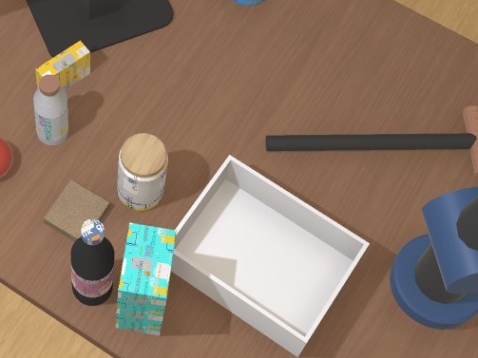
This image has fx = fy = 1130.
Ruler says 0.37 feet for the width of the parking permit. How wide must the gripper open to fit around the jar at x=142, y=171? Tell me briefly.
I'd say 0.2 feet.
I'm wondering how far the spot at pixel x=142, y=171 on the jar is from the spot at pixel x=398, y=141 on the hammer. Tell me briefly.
They're about 1.4 feet apart.
